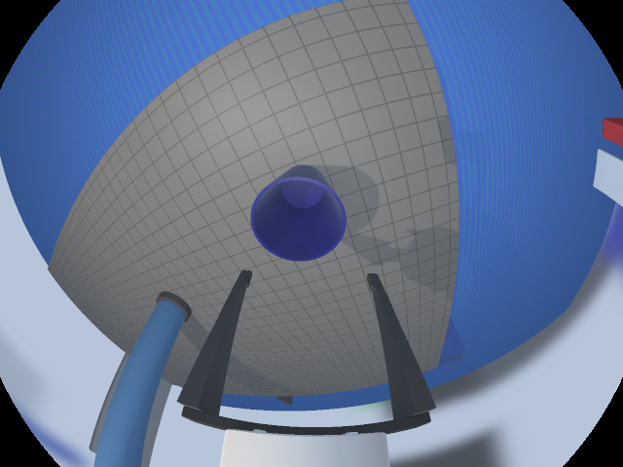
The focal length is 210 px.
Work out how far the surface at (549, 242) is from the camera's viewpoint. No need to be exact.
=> around 1.08 m
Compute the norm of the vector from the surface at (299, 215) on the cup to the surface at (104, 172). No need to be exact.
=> around 0.36 m
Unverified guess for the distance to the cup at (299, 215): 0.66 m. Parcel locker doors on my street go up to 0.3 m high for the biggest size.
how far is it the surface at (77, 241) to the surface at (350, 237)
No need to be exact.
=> around 0.69 m
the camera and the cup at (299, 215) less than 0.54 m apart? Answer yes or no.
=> yes
